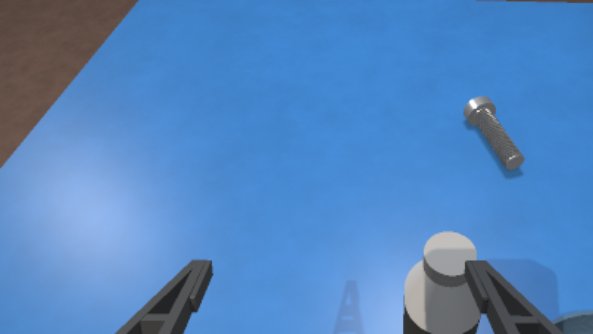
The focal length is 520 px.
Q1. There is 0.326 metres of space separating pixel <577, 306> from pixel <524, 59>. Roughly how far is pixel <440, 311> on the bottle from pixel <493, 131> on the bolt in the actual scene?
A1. I get 0.264 metres.

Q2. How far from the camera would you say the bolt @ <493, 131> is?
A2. That's 0.512 metres.

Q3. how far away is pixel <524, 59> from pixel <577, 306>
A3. 0.326 metres

